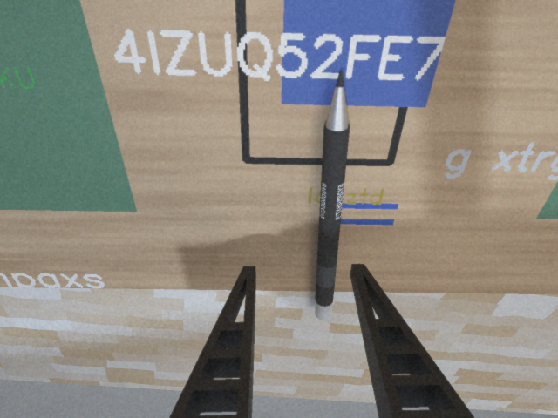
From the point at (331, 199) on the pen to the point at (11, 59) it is 11.2 centimetres.
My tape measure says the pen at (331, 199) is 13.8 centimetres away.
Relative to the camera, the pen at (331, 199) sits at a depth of 13.8 centimetres.
